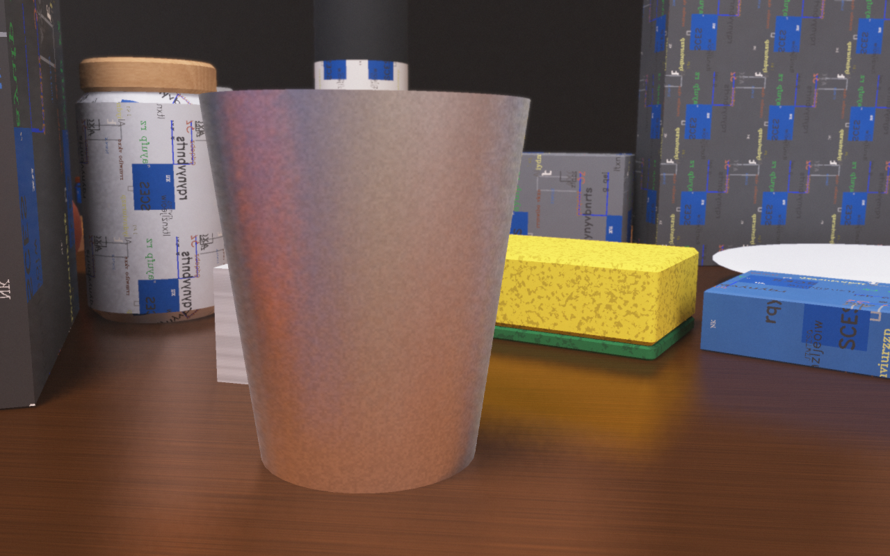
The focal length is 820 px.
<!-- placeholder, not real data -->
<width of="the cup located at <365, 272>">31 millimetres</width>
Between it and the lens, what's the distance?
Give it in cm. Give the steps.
Real span ~ 6.8 cm
Edges: (232, 290), (499, 292)
Apparent span = sqrt((499 - 232)**2 + (292 - 290)**2) = 267 px
Distance from the camera = focal length * real span / apparent span = 820 * 6.8 / 267 = 20.9 cm
